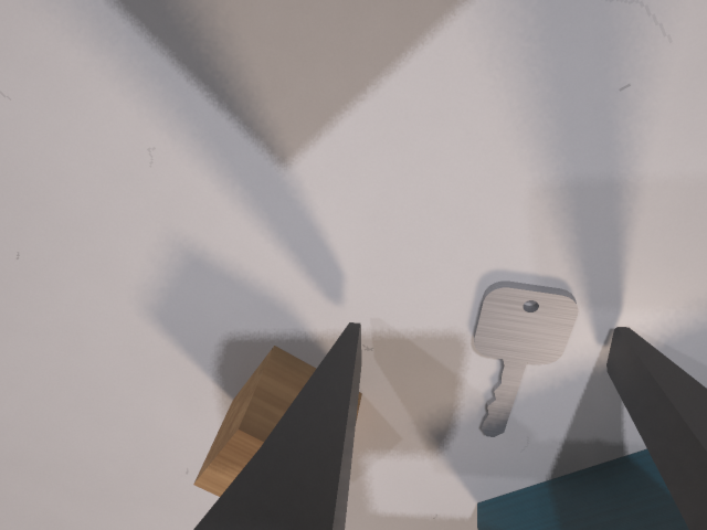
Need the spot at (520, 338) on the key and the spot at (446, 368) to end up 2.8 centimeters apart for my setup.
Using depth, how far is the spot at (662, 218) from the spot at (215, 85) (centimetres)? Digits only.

10.5

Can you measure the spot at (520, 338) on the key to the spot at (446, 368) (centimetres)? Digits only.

2.5

